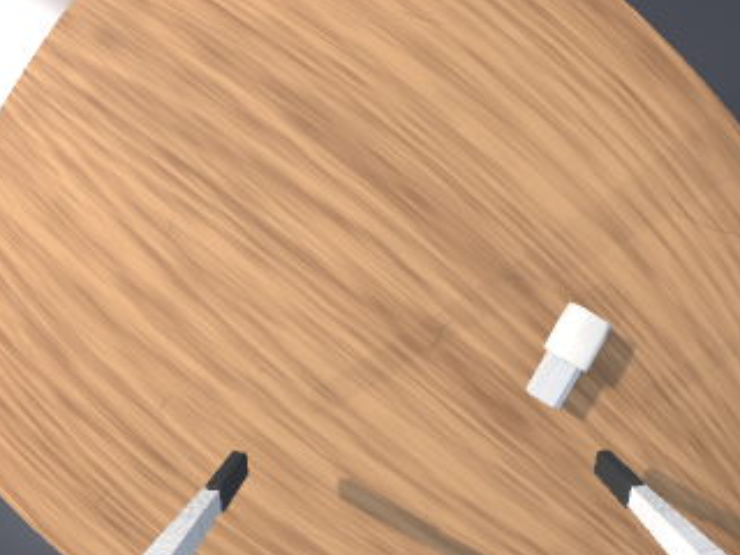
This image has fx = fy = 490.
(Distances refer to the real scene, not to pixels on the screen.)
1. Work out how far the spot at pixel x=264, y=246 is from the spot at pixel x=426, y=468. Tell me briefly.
I'd say 0.094 m.
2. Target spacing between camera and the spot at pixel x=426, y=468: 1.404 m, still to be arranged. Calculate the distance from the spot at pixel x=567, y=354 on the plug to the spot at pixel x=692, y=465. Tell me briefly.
Approximately 0.086 m.
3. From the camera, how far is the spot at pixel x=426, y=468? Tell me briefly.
Looks like 0.159 m.
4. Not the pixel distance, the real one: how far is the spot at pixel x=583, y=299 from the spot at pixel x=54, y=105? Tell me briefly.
Roughly 0.21 m.
